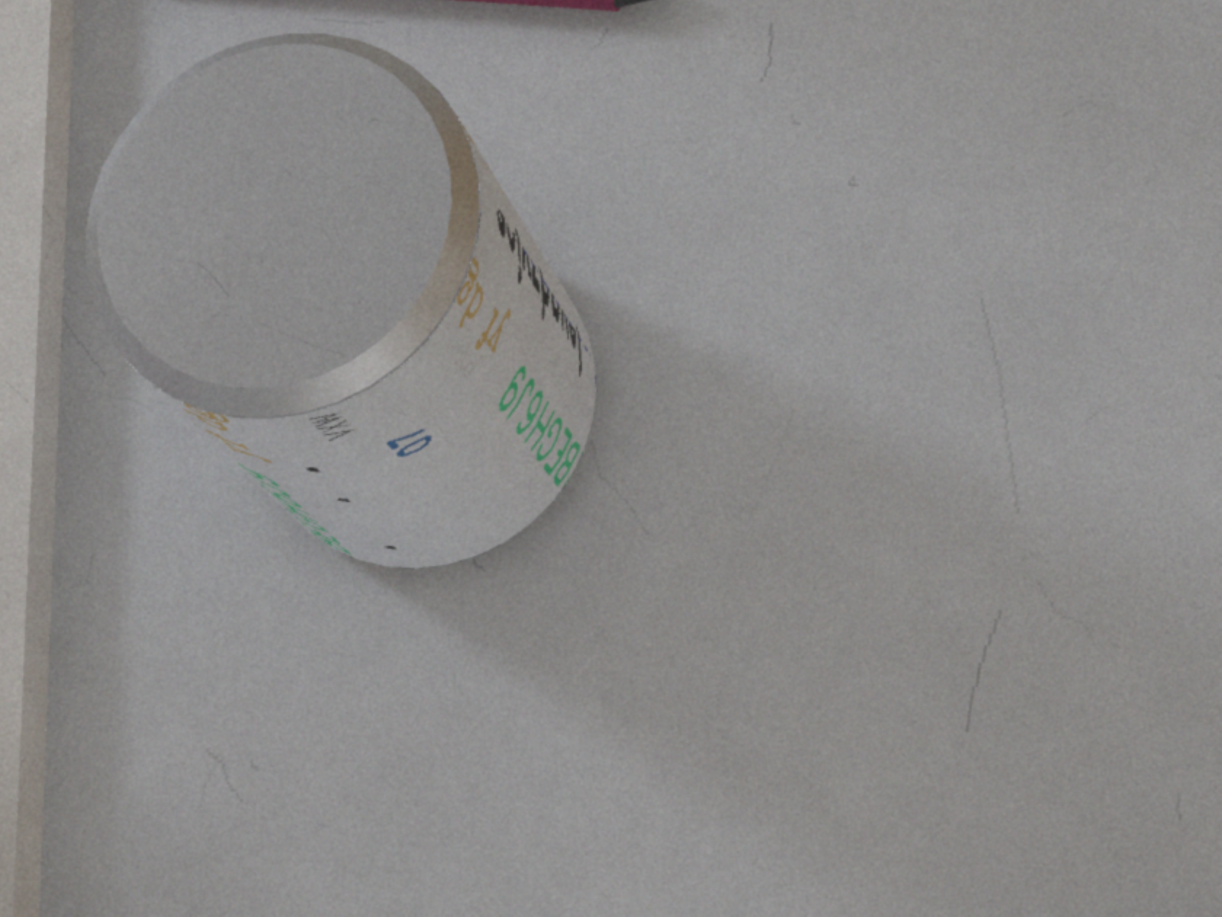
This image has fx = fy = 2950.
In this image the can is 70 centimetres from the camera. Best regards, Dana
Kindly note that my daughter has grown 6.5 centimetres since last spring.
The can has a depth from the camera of 70 centimetres.
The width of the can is 9.6 centimetres.
